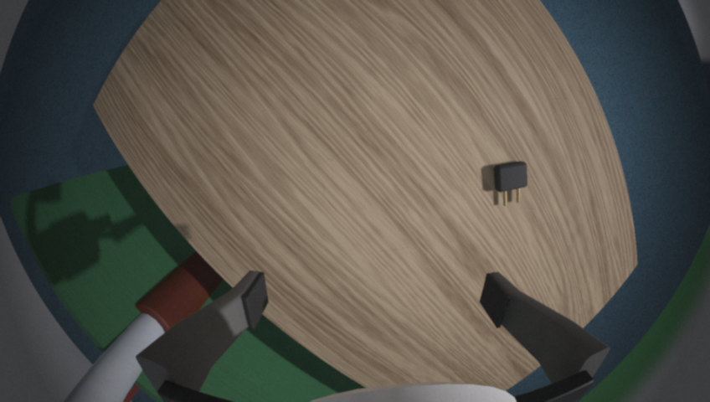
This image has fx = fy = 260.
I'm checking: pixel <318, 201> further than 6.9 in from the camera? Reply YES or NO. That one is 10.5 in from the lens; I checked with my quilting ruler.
YES

